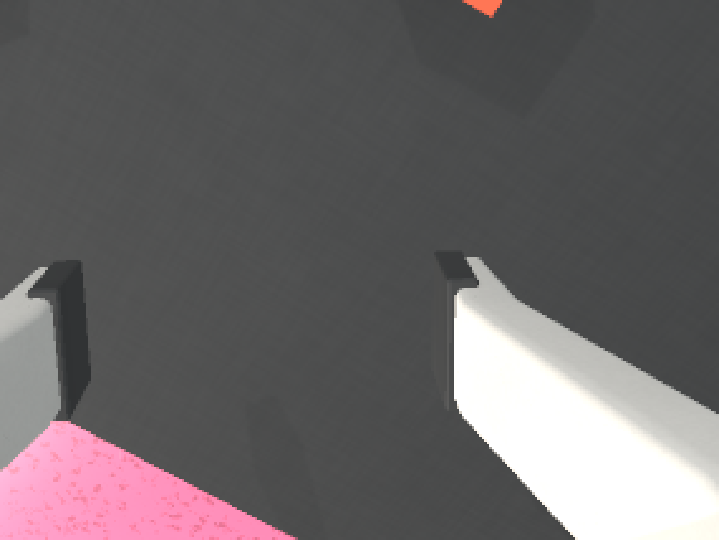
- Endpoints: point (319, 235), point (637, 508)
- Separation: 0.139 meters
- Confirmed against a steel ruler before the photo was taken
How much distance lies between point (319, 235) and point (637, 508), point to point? 0.139 meters
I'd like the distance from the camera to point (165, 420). ~0.268 meters
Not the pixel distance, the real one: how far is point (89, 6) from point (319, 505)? ~0.171 meters
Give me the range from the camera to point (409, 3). ~0.198 meters
